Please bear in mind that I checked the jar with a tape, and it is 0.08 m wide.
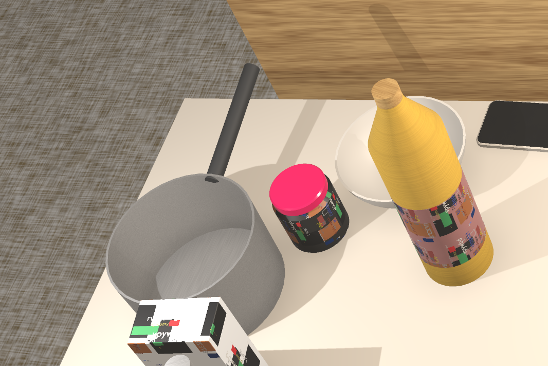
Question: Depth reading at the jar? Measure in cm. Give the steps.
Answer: True size: about 8.0 cm, as given
Edges: (280, 222), (336, 193)
Size in the image = sqrt((336 - 280)^2 + (222 - 193)^2) = 63 px
Focal length: about 1300 px
Depth = focal length * true size / size in the image = 1300 * 8.0 / 63 = 165.1 cm
